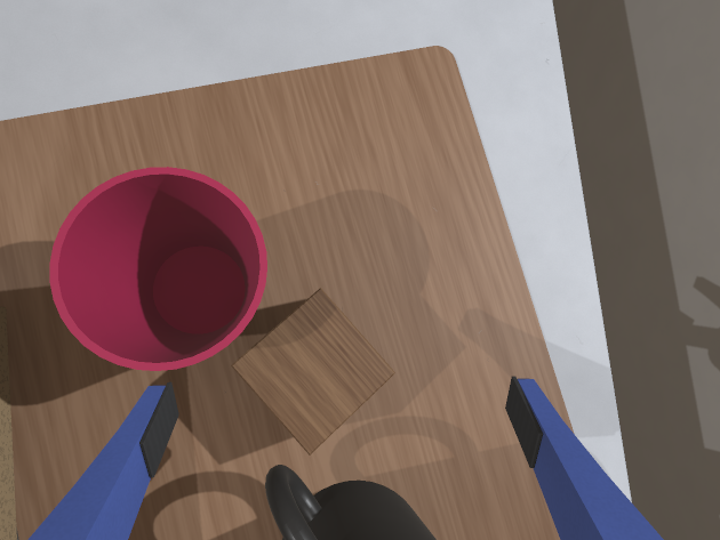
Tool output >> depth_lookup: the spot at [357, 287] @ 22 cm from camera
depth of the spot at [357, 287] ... 22 cm
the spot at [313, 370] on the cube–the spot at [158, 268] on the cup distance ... 8.4 cm
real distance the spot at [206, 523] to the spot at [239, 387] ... 5.5 cm
